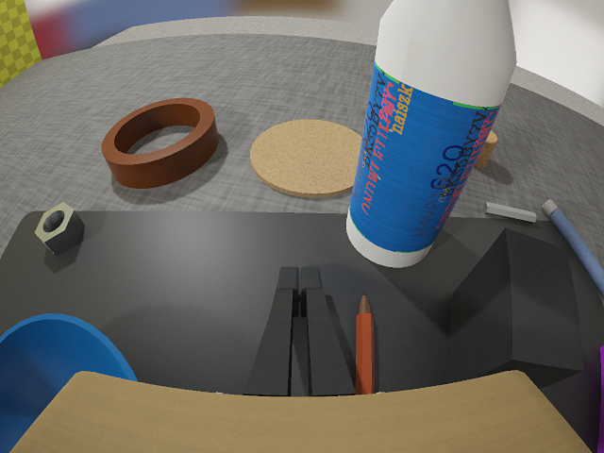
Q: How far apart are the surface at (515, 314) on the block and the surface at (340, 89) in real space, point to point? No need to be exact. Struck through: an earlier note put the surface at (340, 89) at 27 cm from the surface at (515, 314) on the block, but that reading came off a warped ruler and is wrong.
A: 29 cm
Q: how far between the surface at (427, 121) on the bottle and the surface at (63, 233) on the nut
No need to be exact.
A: 22 cm
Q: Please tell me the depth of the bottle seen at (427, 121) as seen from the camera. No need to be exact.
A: 10 cm
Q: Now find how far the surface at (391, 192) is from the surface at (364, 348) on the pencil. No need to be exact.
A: 7 cm
